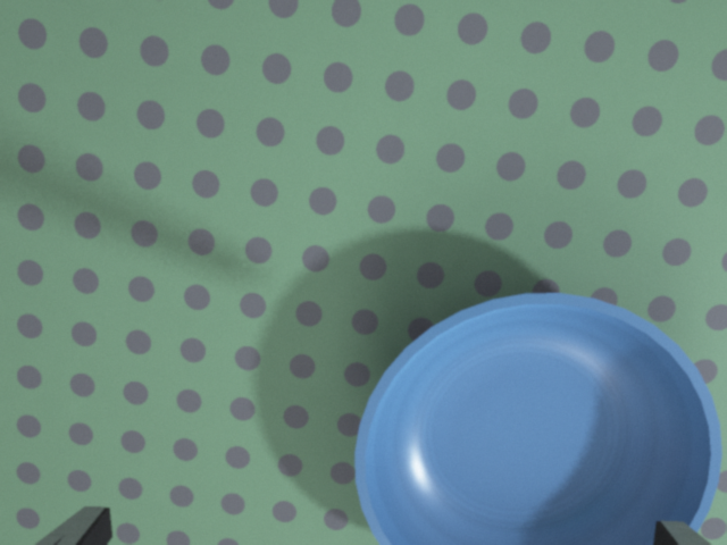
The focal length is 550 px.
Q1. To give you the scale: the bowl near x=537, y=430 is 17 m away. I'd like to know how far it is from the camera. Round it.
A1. Roughly 17 centimeters. The 17 m figure must have the wrong number or unit.

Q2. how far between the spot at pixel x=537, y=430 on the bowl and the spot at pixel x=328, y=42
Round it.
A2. 13 centimeters

